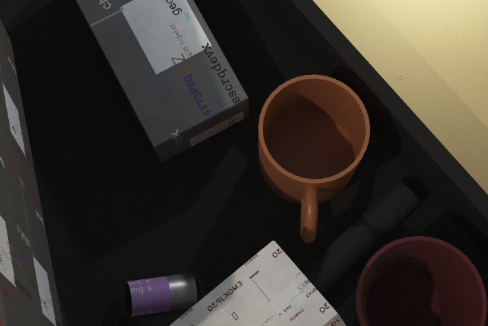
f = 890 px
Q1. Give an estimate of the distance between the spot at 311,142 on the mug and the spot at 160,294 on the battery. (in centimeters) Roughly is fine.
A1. 17cm

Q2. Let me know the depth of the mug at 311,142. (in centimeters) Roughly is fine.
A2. 73cm

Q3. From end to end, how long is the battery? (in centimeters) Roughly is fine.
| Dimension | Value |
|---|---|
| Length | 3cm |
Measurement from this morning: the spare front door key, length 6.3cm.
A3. 3cm

